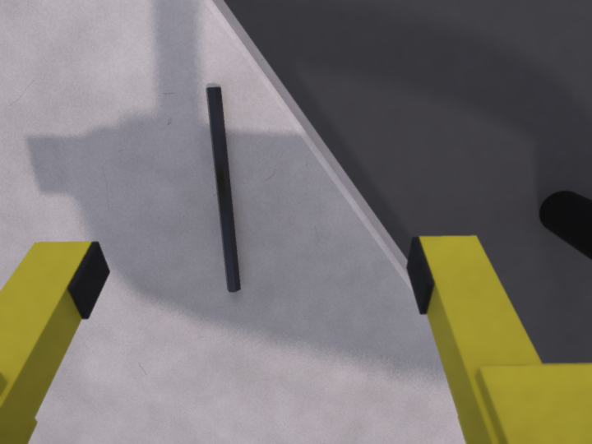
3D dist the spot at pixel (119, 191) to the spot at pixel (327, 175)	8.2 centimeters
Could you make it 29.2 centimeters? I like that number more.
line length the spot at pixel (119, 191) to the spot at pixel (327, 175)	8.2 centimeters
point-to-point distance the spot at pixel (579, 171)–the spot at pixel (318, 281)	91.3 centimeters
